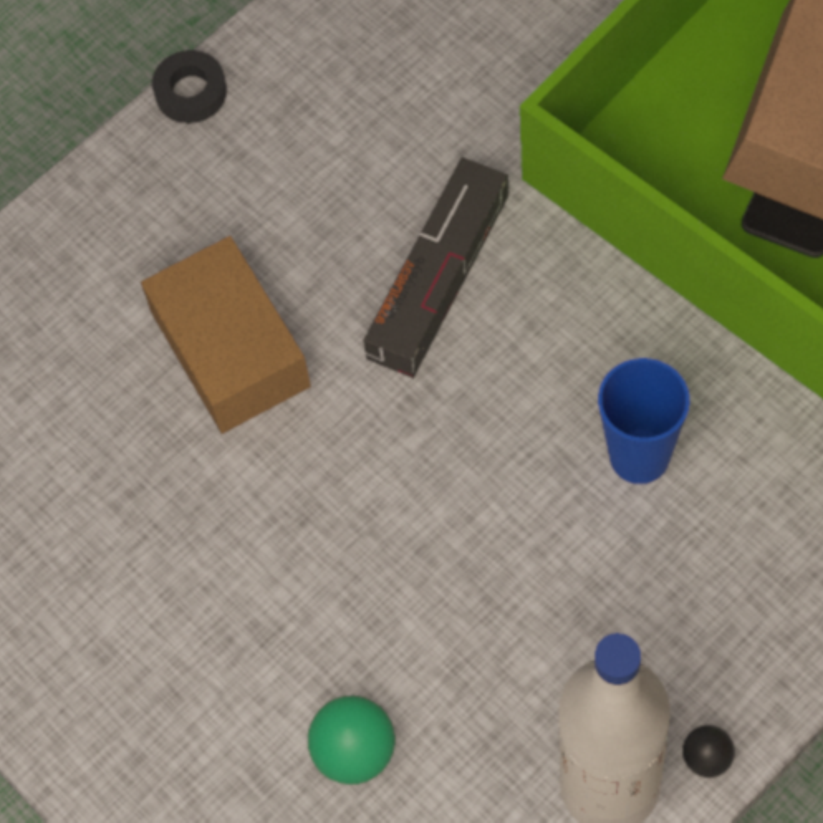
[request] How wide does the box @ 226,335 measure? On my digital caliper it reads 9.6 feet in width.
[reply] That 9.6 feet doesn't fit this picture. I'd estimate 0.3 feet.
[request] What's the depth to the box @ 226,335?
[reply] approximately 6.4 feet
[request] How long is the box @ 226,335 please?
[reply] approximately 0.5 feet
